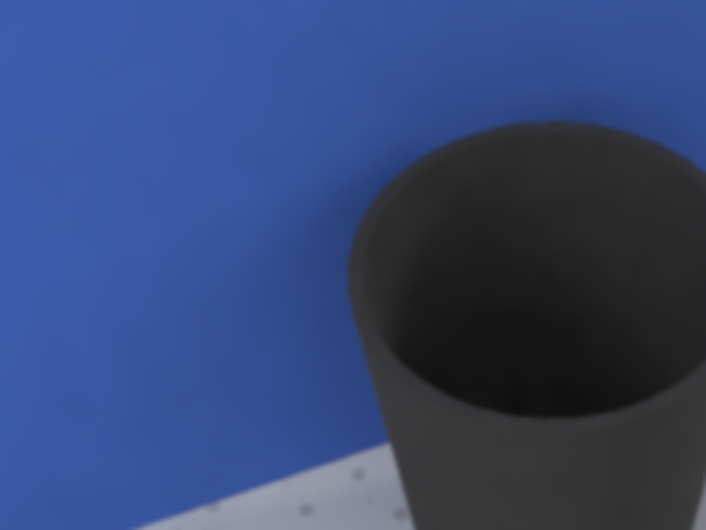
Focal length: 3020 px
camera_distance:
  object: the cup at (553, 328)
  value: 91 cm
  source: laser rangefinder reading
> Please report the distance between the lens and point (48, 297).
around 85 cm
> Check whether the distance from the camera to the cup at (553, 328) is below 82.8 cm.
no
